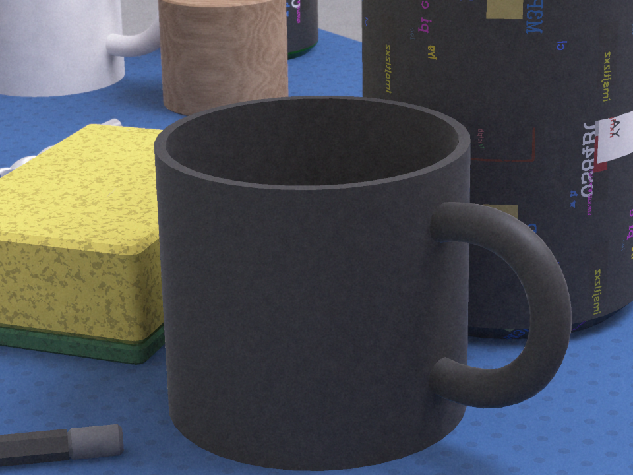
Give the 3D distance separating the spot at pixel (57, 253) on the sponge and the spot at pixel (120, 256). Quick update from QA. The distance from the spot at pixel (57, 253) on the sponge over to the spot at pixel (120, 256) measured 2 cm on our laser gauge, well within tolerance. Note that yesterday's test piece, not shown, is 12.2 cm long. 2 cm
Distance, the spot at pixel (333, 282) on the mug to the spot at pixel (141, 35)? 37.1 cm
